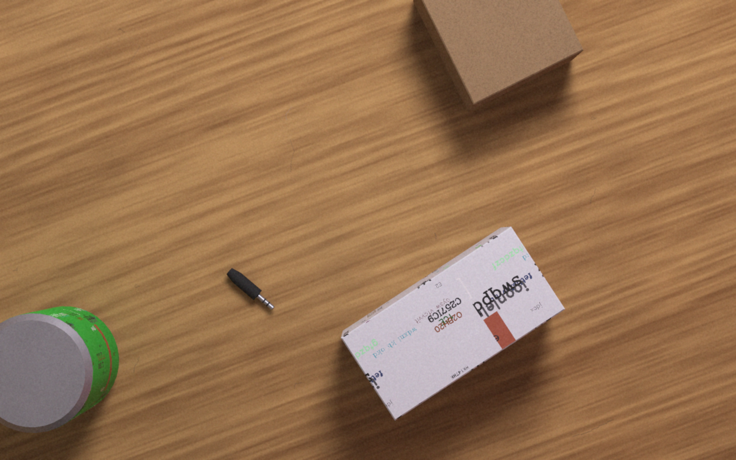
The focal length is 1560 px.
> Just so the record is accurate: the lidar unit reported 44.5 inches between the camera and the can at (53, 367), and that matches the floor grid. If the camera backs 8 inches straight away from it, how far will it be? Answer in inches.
52.5 inches
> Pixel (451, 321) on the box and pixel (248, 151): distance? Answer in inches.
9 inches
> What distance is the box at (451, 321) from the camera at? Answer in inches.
45.9 inches
